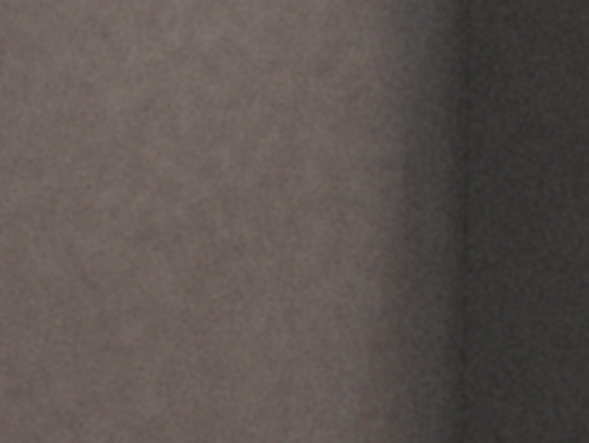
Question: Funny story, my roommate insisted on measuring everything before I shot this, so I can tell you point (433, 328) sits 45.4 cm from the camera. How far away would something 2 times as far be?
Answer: 90.8 cm

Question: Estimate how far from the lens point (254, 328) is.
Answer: approx. 35.2 cm

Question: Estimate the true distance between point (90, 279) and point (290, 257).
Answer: approx. 7.6 cm

